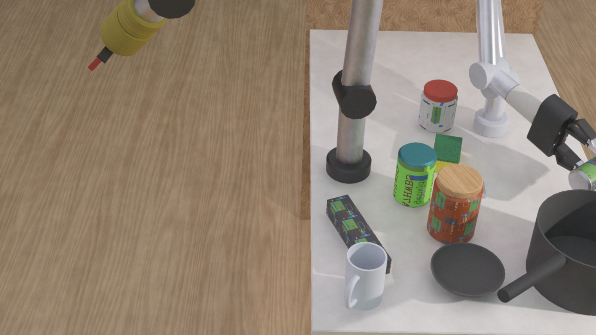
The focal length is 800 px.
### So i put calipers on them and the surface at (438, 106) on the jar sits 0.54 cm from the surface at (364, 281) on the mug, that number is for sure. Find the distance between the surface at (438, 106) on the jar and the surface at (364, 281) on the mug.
About 0.54 meters, going by the photo. Is 0.54 cm a typo?

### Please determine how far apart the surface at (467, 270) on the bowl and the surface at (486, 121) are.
approximately 0.43 meters

